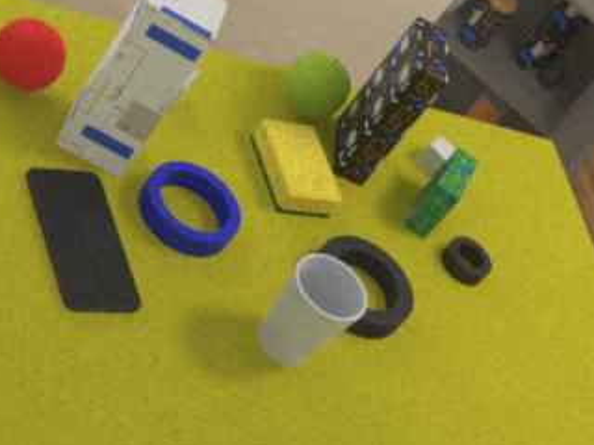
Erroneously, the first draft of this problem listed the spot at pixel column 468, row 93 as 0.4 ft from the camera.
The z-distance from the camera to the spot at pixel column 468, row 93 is 10 ft.
